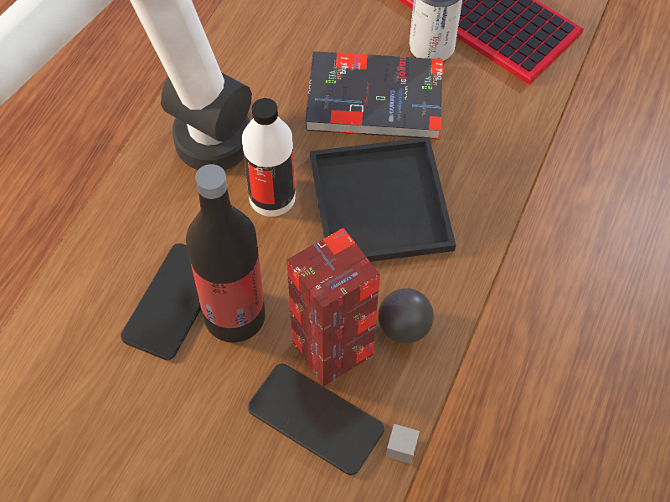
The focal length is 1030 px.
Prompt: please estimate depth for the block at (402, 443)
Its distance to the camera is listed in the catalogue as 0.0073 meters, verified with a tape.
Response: That 0.0073 meters doesn't fit this picture. I'd estimate 1.155 meters.

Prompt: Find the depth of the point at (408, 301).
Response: 1.204 meters.

